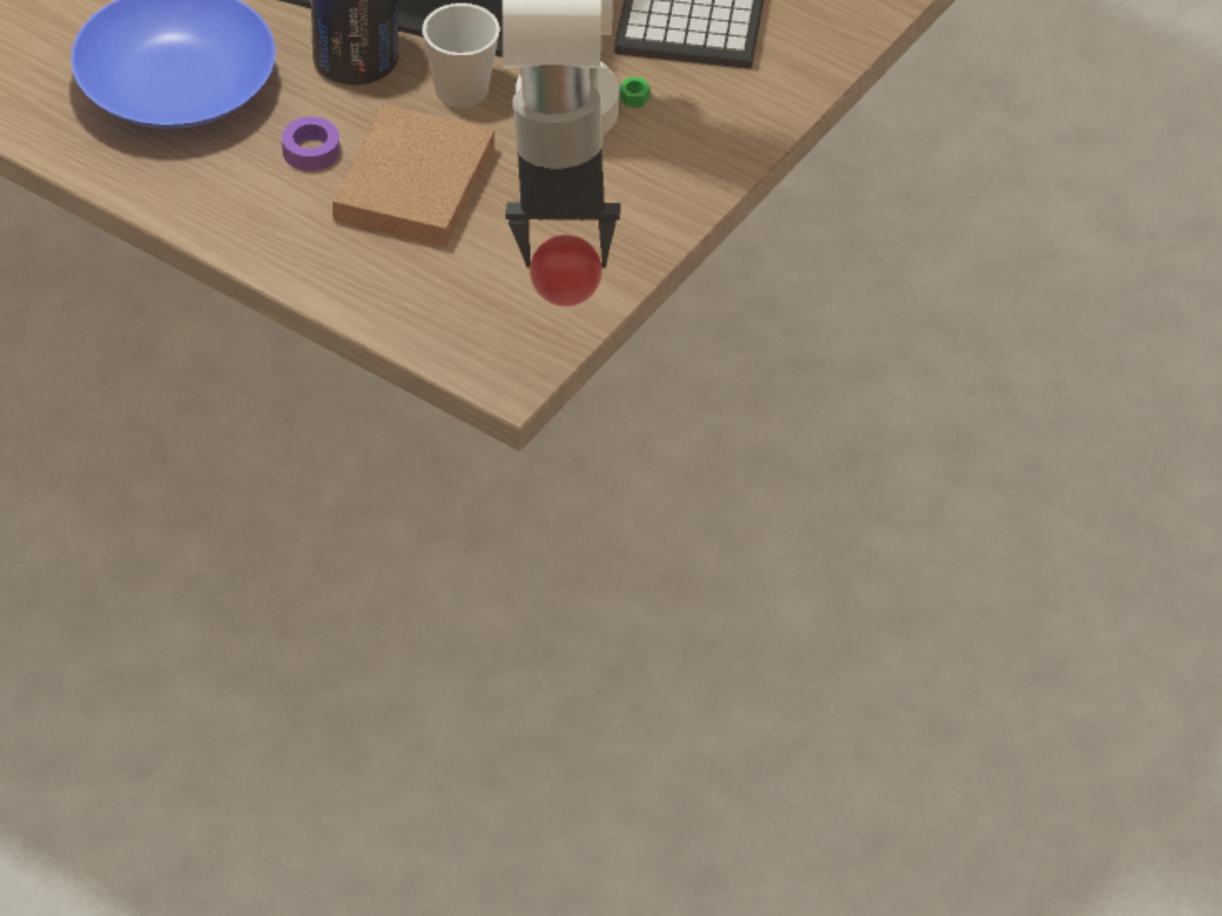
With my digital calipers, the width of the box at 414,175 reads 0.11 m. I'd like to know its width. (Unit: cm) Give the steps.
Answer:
Physical size ≈ 11.0 cm (from the question)
No estimate is needed, so the answer is 11.0 cm.
